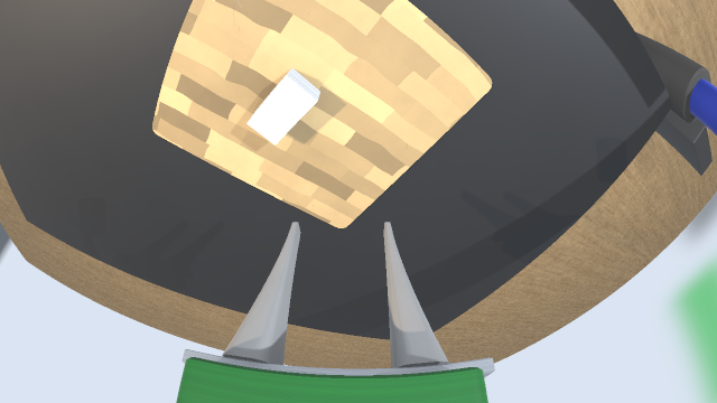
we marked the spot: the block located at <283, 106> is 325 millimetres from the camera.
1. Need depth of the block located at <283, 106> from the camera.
325 millimetres
